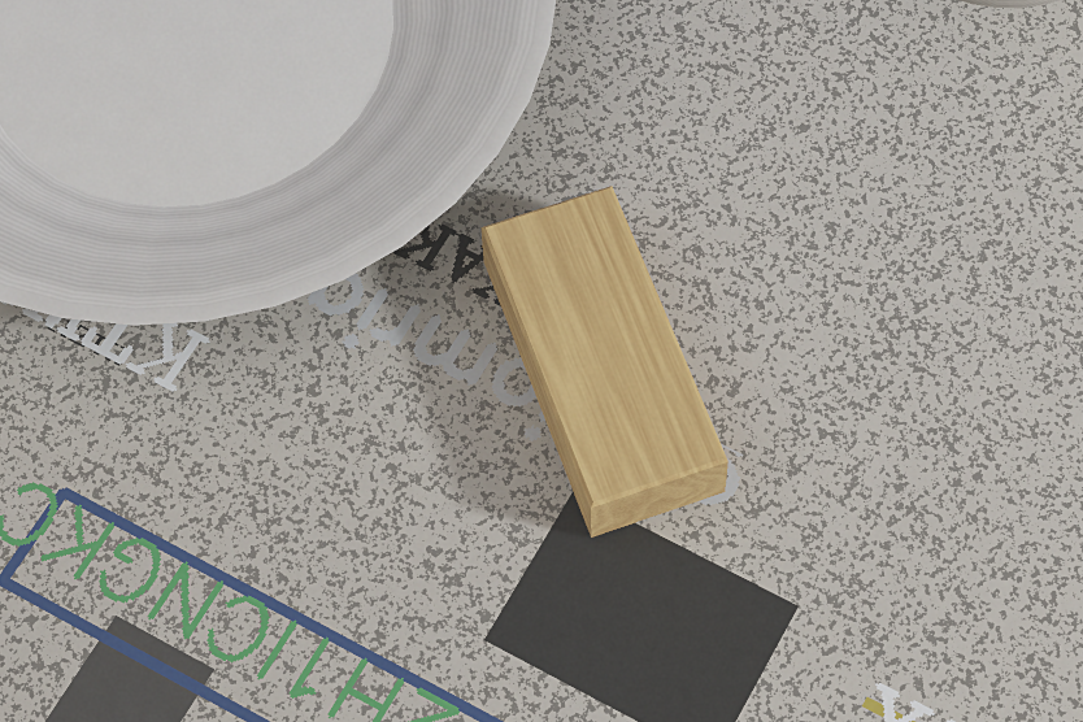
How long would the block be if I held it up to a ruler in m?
The true length of the block, not its pixel size, is 0.06m.
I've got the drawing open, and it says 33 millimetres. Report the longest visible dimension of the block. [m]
The overall length of the block works out to 0.033m.
